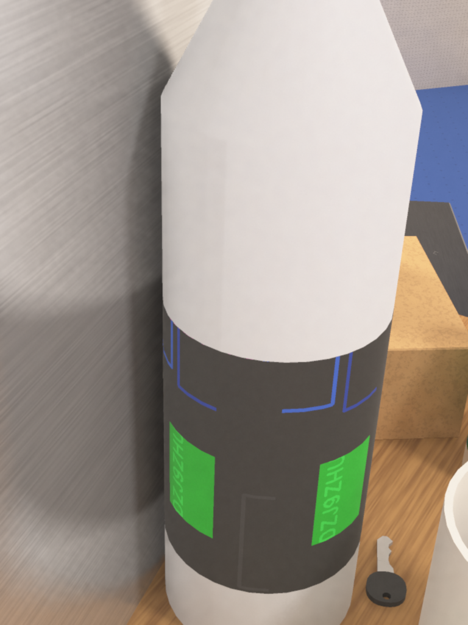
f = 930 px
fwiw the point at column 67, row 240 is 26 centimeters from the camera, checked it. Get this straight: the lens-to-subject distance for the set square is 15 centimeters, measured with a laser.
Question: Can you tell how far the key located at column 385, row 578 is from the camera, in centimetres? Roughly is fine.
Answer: It's 40 centimeters away.

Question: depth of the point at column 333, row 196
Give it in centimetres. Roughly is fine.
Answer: The depth is 26 centimeters.

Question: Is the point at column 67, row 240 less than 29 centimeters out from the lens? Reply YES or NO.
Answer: YES

